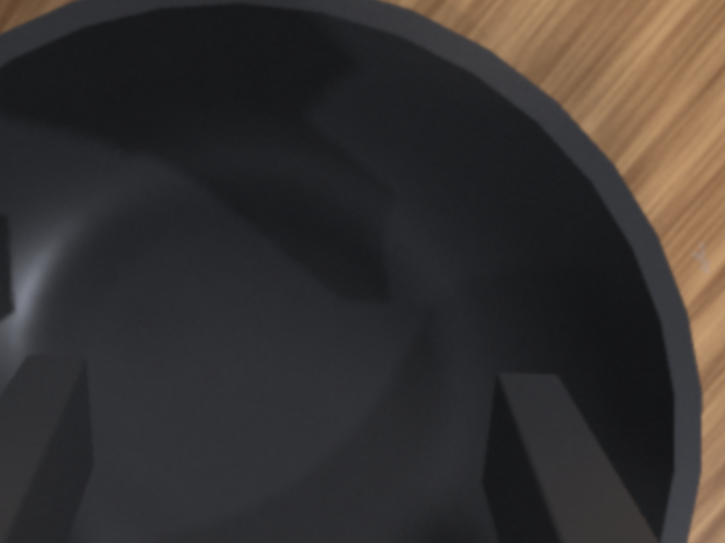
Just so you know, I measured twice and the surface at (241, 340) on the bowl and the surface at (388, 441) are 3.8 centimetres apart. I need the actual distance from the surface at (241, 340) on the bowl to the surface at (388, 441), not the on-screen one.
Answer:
3.8 centimetres.
